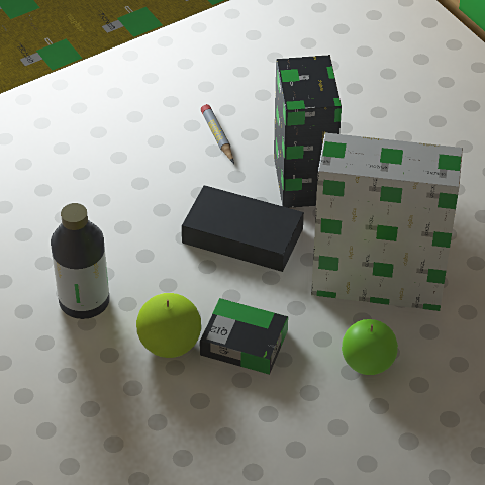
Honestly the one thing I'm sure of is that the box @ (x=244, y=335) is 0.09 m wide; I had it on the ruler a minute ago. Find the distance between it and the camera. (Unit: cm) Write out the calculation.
Actual size = 9.0 cm (your figure)
Edge pixels: (207, 325), (281, 346)
Apparent size = sqrt((281 - 207)**2 + (346 - 325)**2) = 77 px
Focal length ~ 1510 px
Depth = focal length * actual size / apparent size = 1510 * 9.0 / 77 = 176.5 cm
